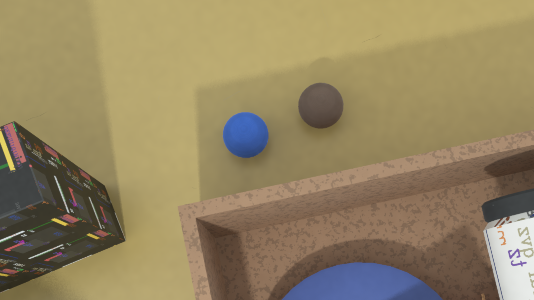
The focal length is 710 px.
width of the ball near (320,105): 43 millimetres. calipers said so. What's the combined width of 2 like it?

That would be 86 millimetres.

